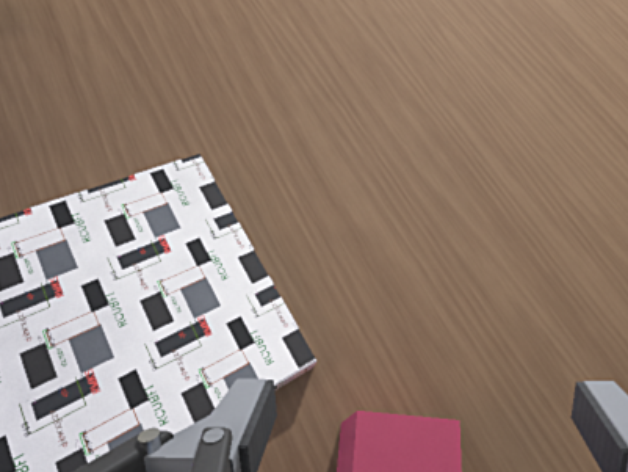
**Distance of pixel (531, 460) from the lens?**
0.25 m

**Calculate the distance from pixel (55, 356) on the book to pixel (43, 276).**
0.05 m

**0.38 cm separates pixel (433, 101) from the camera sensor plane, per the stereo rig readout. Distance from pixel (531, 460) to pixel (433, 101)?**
0.29 m

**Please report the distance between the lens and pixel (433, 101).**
It looks closer to 0.38 m, so I'd double-check that 0.38 cm.

